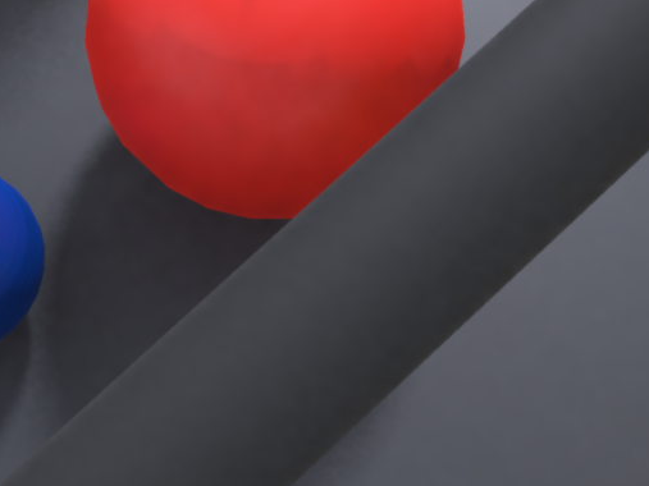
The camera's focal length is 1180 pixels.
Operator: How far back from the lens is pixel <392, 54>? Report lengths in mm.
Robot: 214 mm
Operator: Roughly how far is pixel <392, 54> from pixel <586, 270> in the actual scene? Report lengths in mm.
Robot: 78 mm
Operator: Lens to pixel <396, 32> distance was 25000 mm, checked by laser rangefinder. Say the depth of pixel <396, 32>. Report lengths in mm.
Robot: 25000 mm can't be right. It looks like about 213 mm.
